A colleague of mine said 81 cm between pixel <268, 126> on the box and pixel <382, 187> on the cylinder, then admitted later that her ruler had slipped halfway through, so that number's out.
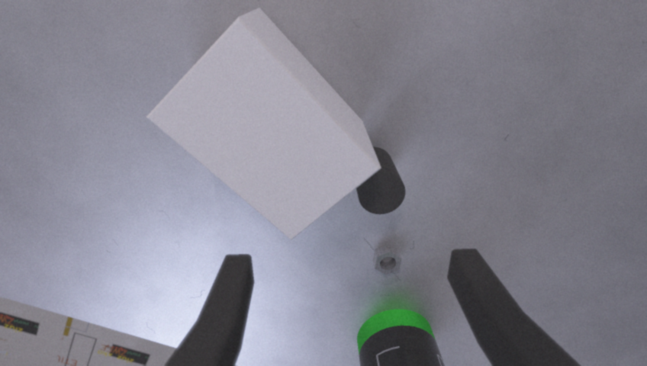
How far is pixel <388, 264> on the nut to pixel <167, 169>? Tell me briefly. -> Around 14.8 cm, point to point.
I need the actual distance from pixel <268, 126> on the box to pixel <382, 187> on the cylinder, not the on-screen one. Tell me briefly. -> The distance is about 7.3 cm.
